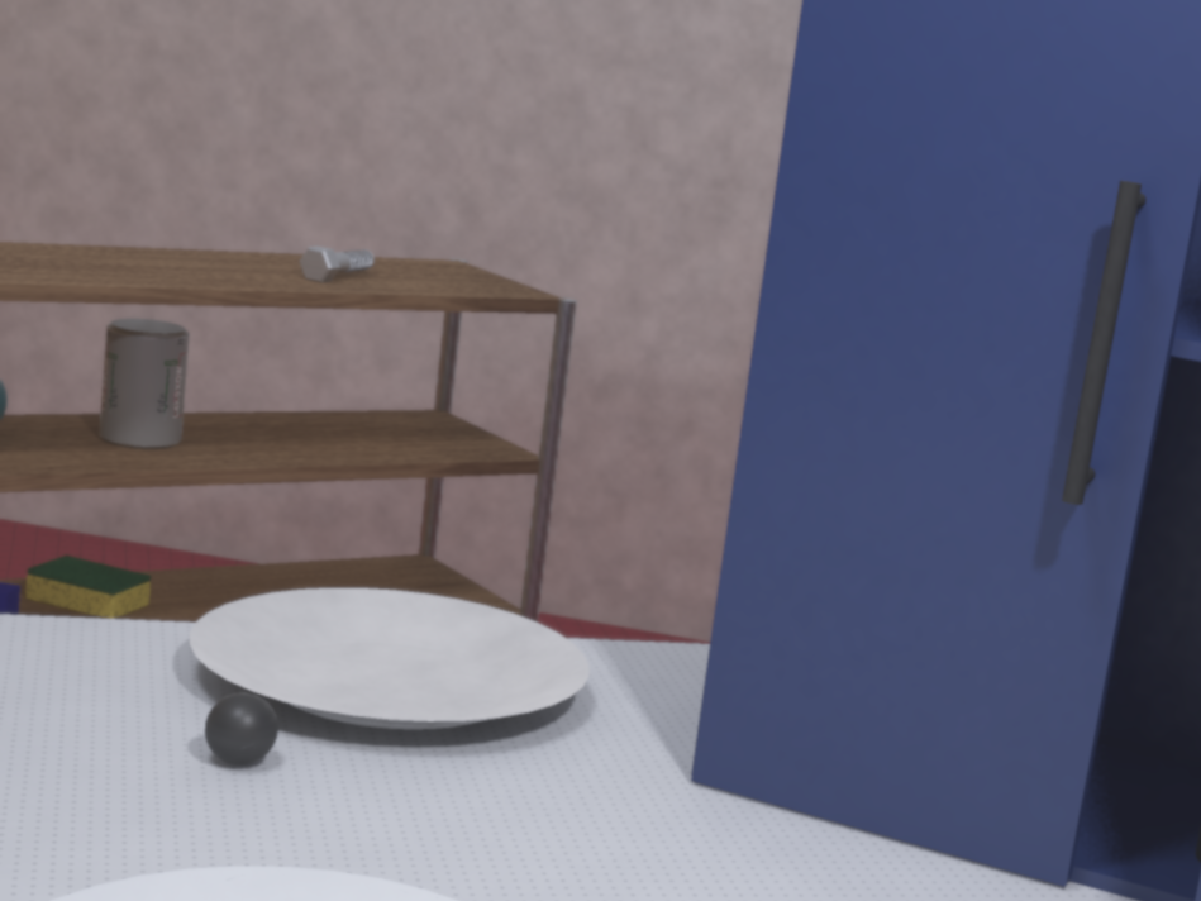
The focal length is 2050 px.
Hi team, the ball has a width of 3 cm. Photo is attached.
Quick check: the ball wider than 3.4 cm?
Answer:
No.
